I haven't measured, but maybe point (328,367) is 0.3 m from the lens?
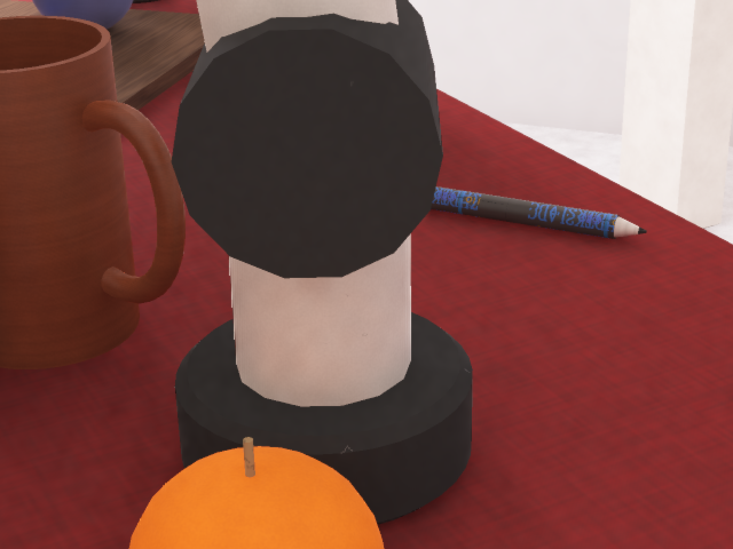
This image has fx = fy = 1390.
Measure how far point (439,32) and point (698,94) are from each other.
That's roughly 0.862 m.
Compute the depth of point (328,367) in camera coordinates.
About 0.418 m from the camera.
